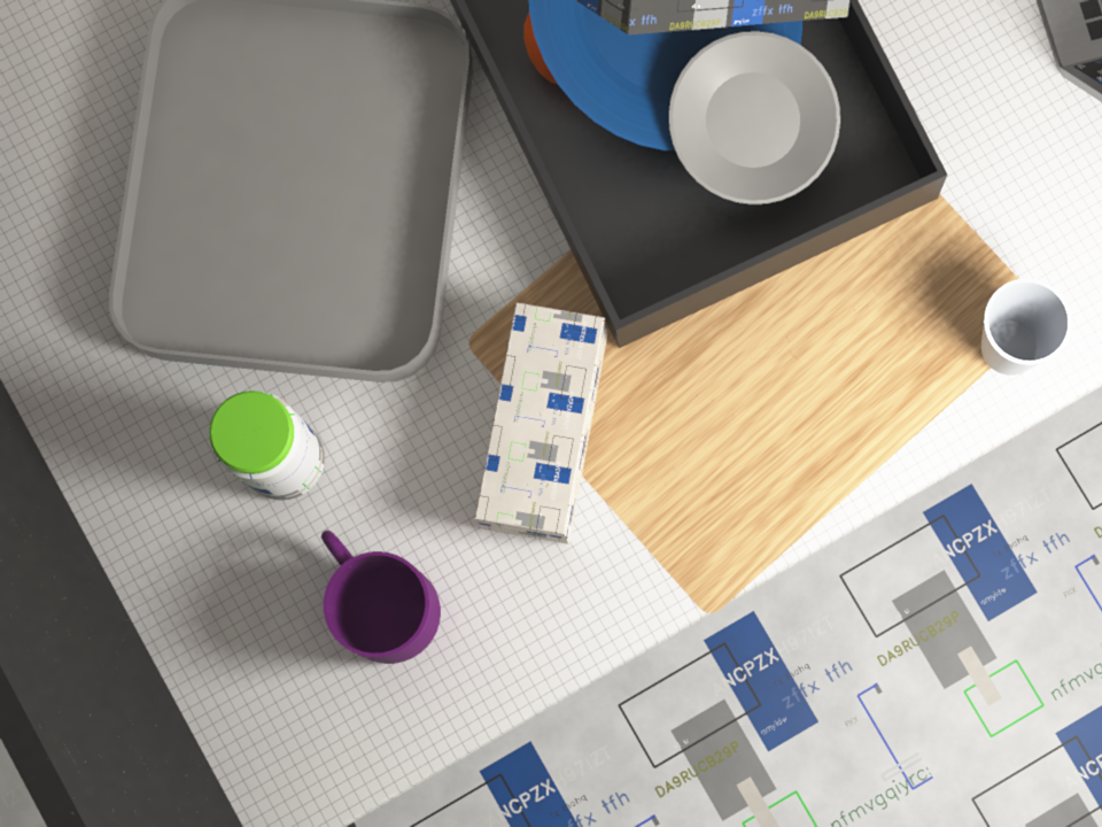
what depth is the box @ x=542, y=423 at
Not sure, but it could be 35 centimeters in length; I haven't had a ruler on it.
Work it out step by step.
Actual size ≈ 18.5 cm
Edge pixels: (521, 535), (562, 310)
Size in the image = √((562 − 521)² + (535 − 310)²) = 229 px
Focal length ≈ 2280 px
Distance = focal length × actual size / size in the image = 2280 × 18.5 / 229 = 184.2 cm
